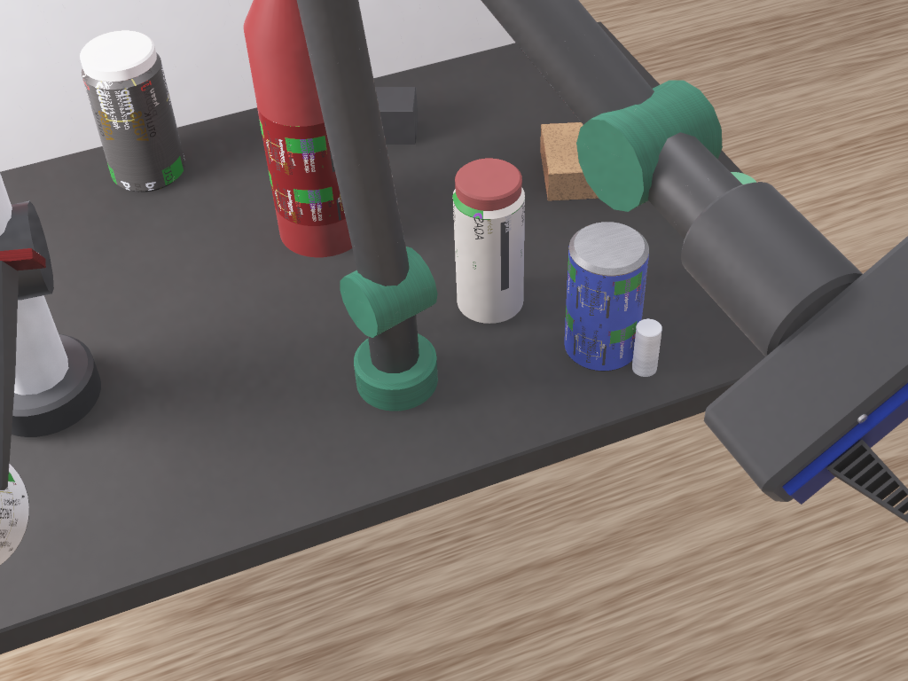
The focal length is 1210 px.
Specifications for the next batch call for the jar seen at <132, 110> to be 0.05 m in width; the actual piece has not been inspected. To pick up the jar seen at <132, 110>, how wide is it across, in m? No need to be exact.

0.08

